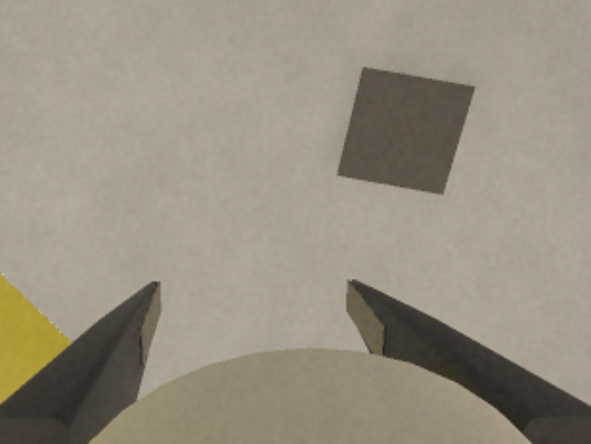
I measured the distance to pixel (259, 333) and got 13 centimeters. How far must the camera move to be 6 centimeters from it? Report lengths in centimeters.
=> 7 centimeters
